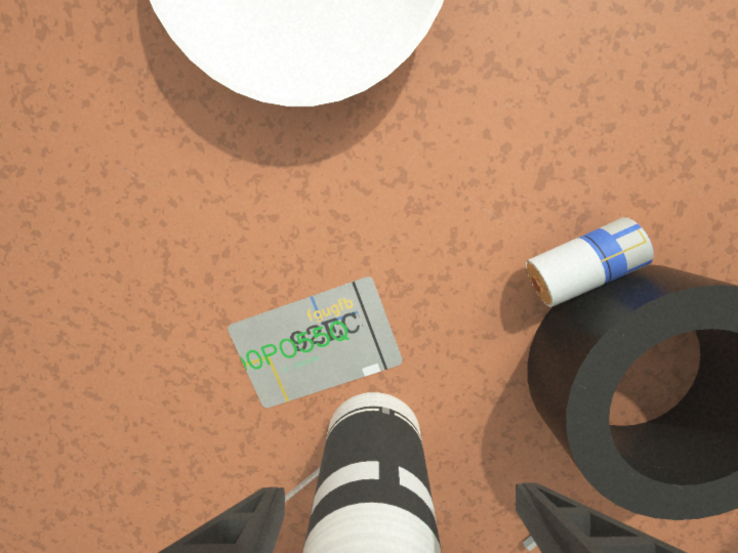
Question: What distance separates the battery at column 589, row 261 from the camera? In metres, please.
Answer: 0.187 metres

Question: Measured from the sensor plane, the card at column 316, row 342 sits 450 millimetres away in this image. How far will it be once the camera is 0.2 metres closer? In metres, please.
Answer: 0.25 metres

